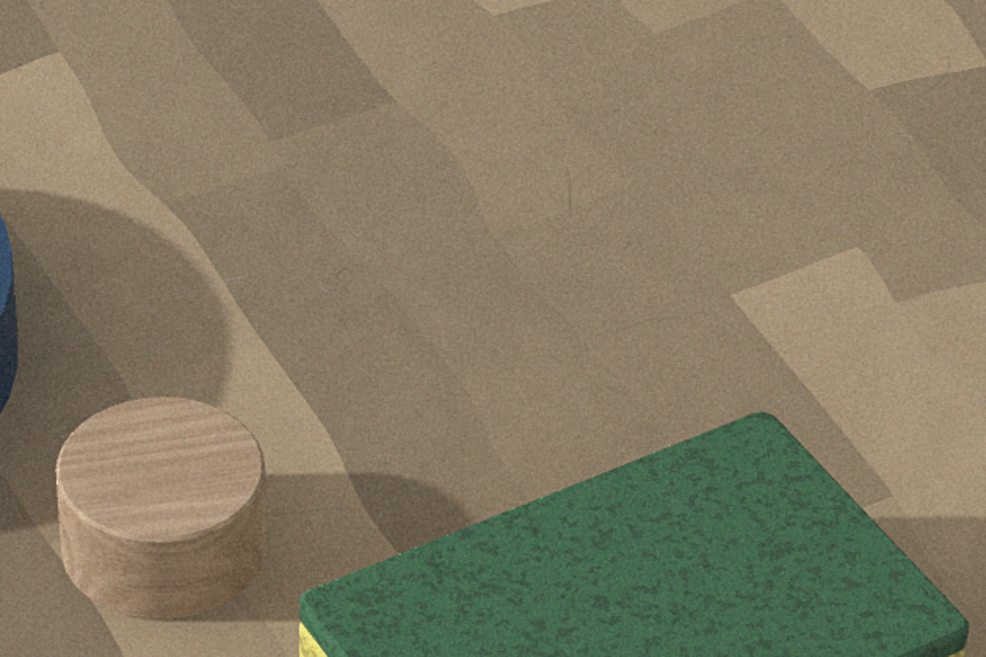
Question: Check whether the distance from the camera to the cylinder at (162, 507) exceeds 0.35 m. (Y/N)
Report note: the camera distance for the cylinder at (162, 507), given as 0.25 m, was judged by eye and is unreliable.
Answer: Y

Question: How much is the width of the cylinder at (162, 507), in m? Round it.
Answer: approximately 0.04 m

